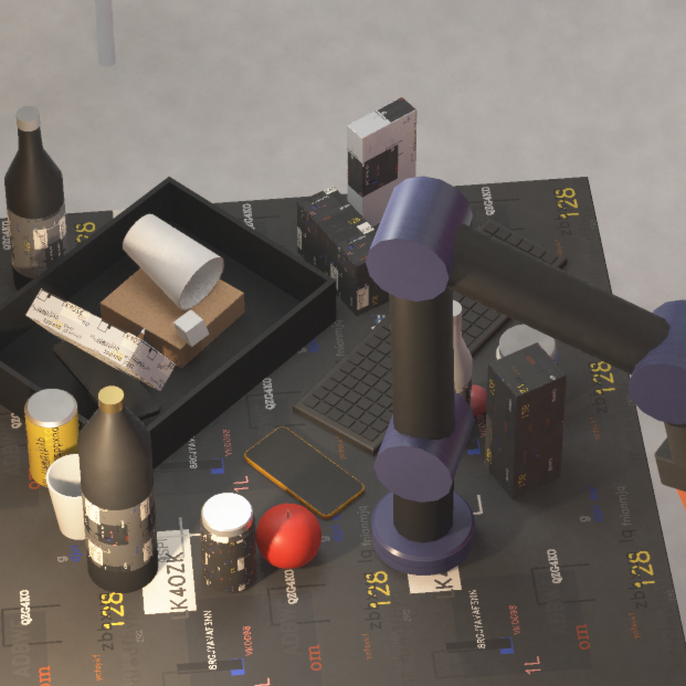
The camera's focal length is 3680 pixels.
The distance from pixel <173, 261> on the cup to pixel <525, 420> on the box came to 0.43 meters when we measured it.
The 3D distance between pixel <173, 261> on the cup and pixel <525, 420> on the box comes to 0.43 meters.
